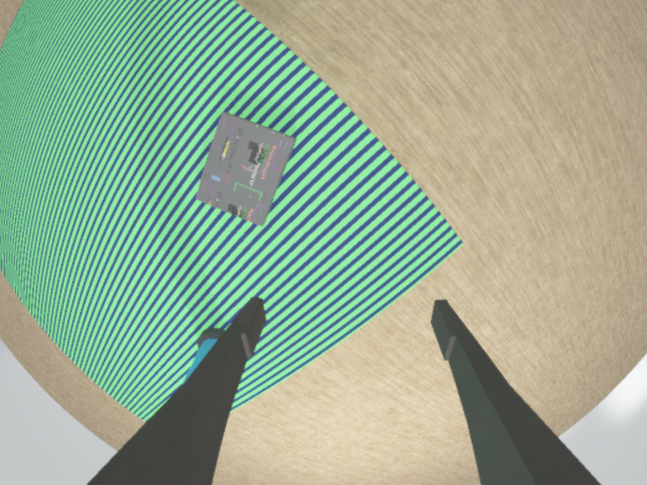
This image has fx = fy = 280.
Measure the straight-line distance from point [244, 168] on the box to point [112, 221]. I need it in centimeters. 30.3
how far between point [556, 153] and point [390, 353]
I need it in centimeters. 133
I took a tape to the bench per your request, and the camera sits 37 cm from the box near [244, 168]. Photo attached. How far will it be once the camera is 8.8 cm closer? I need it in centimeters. 28.2
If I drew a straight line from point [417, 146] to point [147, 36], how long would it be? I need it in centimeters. 95.8
